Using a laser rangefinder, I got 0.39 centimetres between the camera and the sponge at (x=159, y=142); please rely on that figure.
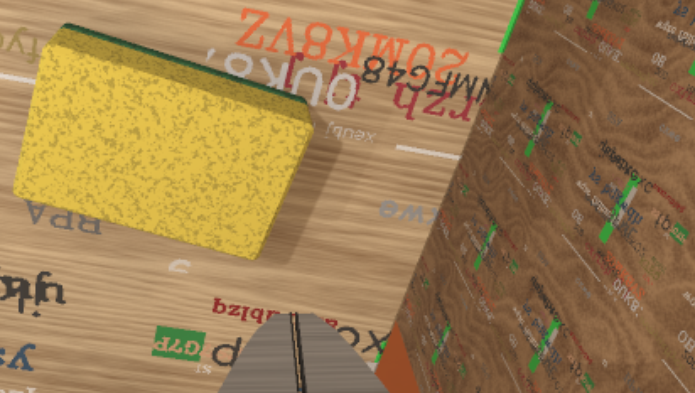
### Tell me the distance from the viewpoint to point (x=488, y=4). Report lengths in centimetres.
24.7 centimetres

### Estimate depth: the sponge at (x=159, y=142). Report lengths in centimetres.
It looks closer to 22.4 centimetres, so I'd double-check that 0.39 centimetres.

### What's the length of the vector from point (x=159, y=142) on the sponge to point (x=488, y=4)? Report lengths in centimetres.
13.7 centimetres

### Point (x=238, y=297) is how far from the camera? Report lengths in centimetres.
30.5 centimetres

